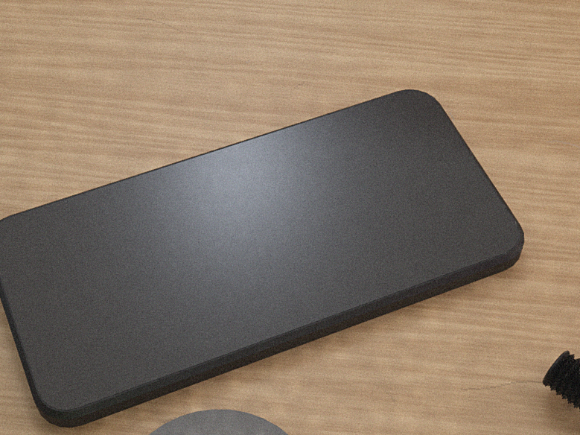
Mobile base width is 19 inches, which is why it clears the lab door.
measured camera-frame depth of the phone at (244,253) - 13 inches
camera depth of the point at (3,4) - 16 inches
